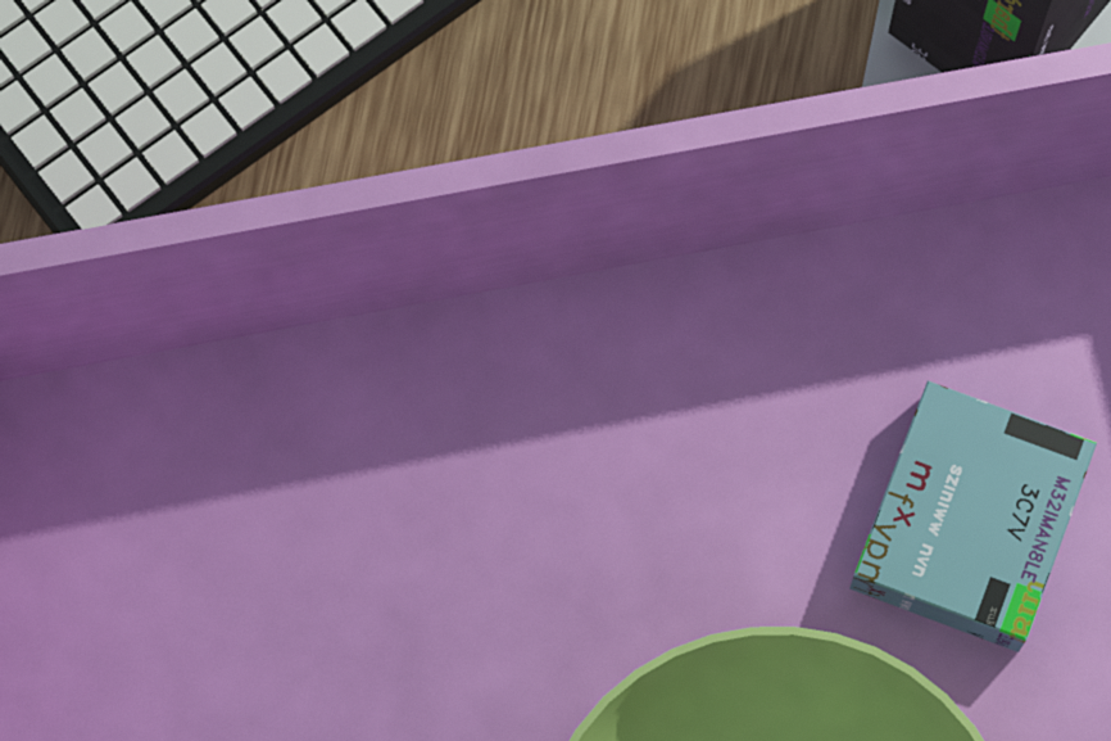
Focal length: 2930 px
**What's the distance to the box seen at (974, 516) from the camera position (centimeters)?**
about 114 cm

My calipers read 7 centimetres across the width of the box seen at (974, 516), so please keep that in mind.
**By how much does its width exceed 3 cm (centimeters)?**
4 cm

